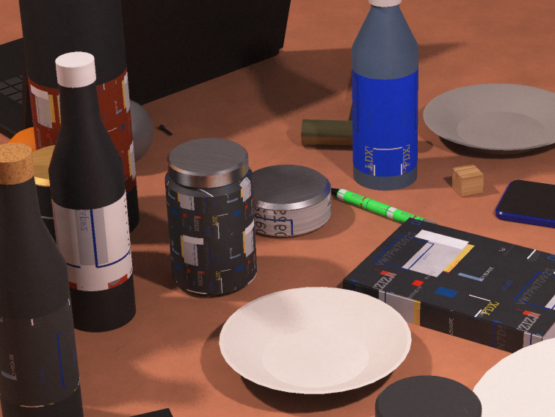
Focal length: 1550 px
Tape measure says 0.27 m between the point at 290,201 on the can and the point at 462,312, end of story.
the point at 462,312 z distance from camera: 1.53 m
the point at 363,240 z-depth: 1.72 m
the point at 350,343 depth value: 1.53 m
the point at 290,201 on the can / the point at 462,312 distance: 0.27 m
